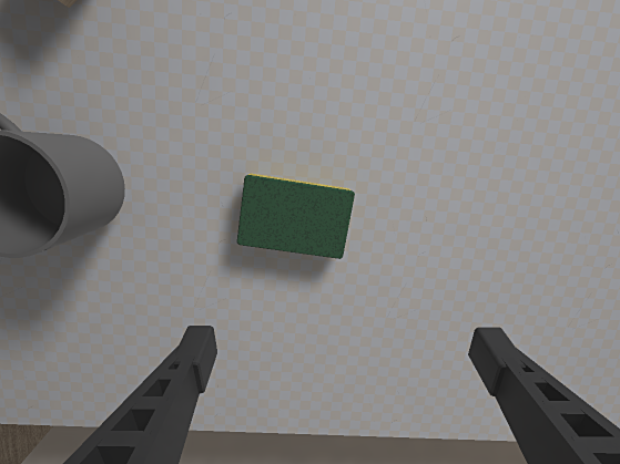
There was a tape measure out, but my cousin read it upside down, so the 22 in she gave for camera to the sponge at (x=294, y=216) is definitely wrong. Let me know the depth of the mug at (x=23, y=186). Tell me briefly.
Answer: In camera coordinates, the mug at (x=23, y=186) has a depth of 11.3 in.
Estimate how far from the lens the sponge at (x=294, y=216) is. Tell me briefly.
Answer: The sponge at (x=294, y=216) is at a depth of 11.3 in.
